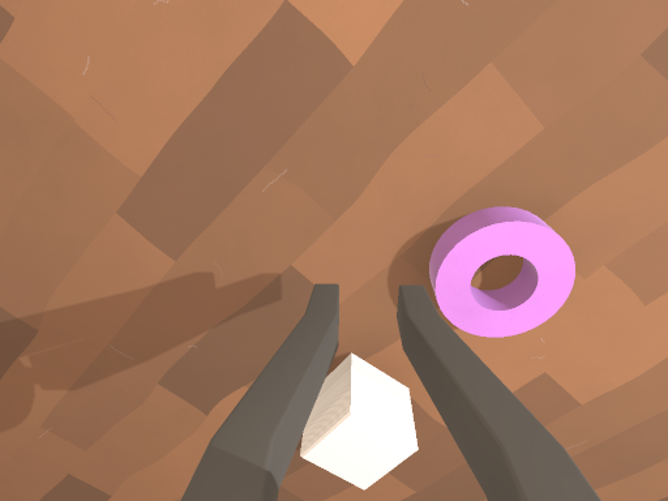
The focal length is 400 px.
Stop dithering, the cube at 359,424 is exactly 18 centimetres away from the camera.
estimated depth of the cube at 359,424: 18 centimetres
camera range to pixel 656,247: 17.7 centimetres
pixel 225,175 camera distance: 17.2 centimetres
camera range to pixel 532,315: 17.7 centimetres
